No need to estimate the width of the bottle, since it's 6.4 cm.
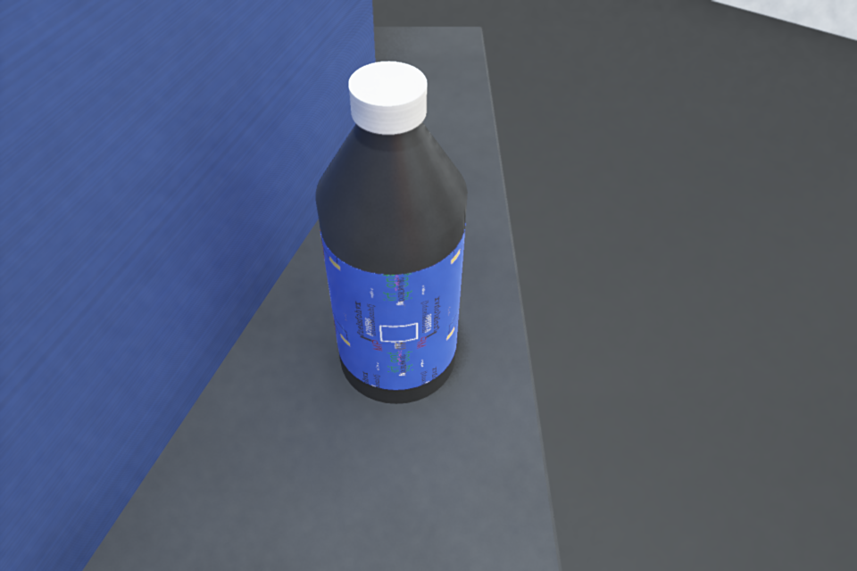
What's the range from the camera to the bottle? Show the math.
Real size = 6.4 cm (from the question)
Endpoints: (320, 227), (463, 237)
Size in the image = √((463 - 320)² + (237 - 227)²) = 143 px
Focal length ≈ 680 px
Distance from the camera = focal length × real size / size in the image = 680 × 6.4 / 143 = 30.4 cm
